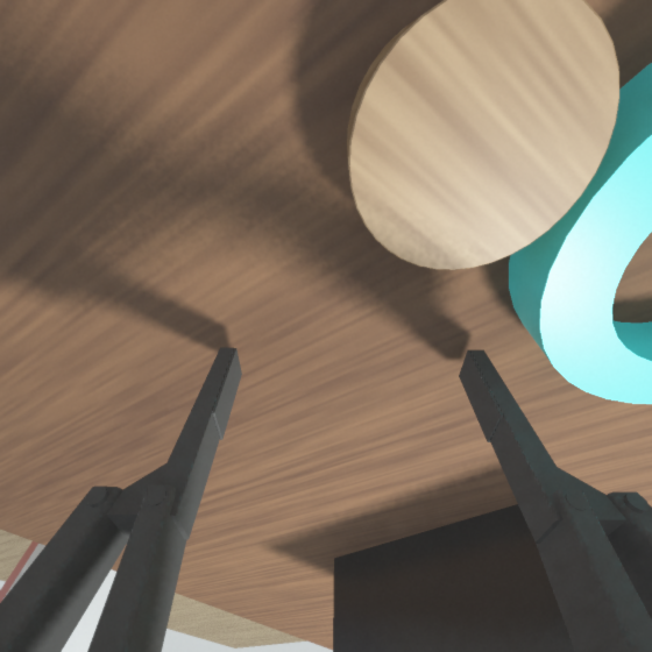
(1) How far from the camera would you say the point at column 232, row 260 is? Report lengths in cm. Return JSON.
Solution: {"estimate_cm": 12}
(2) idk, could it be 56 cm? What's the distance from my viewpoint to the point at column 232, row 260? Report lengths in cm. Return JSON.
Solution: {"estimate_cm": 12}
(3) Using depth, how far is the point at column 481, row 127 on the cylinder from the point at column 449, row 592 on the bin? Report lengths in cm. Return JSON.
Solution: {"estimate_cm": 26.5}
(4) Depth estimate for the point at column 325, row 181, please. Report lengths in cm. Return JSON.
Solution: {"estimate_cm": 10.2}
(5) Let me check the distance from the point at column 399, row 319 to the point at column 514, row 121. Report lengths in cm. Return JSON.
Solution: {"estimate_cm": 7.5}
